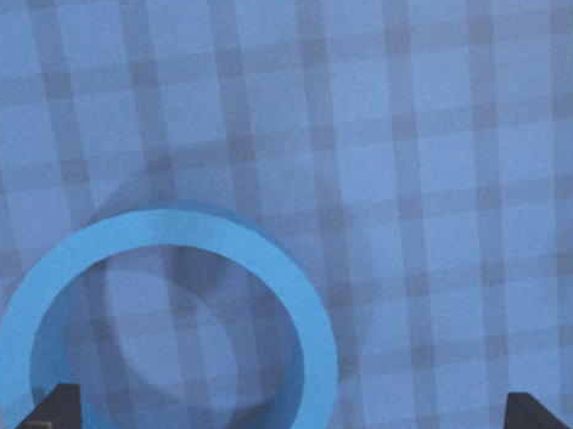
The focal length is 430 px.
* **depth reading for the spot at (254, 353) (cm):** 14.5
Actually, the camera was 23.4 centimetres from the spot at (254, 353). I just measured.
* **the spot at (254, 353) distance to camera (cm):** 23.4
